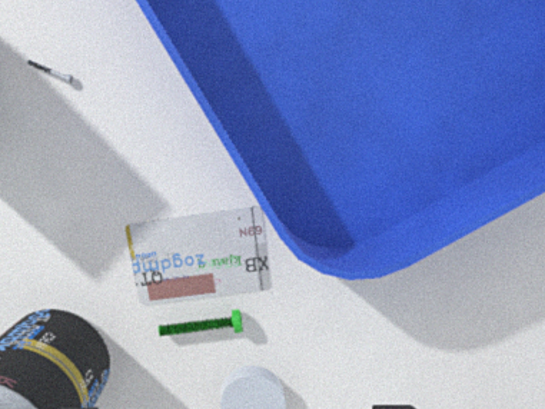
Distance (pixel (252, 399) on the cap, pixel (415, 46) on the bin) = 0.227 meters
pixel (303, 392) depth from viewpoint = 0.32 meters
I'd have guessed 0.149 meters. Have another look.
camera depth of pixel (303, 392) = 0.32 meters
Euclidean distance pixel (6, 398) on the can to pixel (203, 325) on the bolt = 0.13 meters
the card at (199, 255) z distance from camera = 0.303 meters
